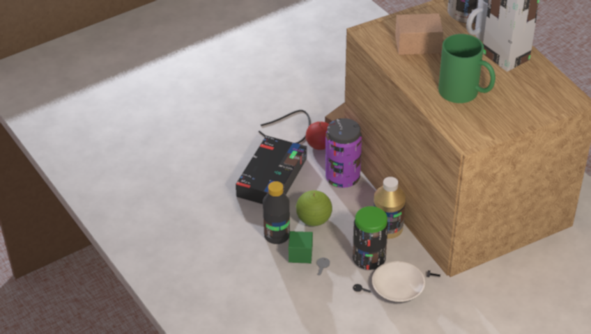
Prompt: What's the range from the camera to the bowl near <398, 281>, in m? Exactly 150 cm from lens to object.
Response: 1.5

